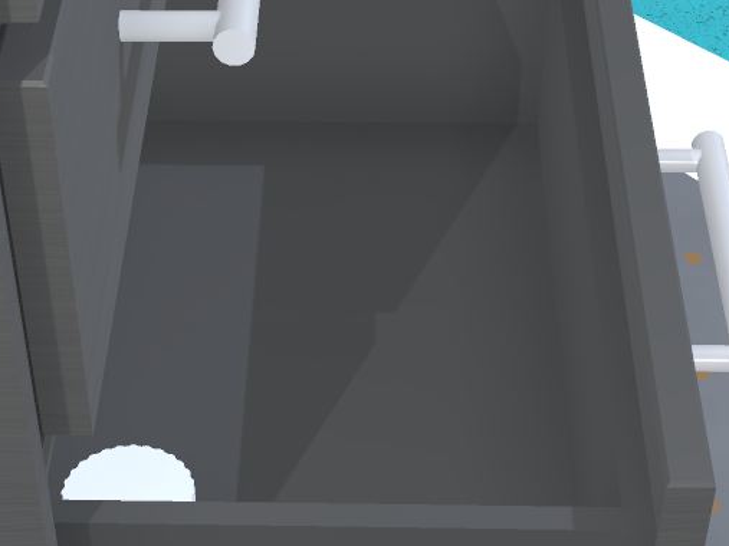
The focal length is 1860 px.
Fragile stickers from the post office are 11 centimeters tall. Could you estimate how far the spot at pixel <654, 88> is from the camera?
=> approximately 78.2 centimeters
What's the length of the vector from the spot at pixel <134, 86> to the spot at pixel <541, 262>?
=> approximately 20.6 centimeters
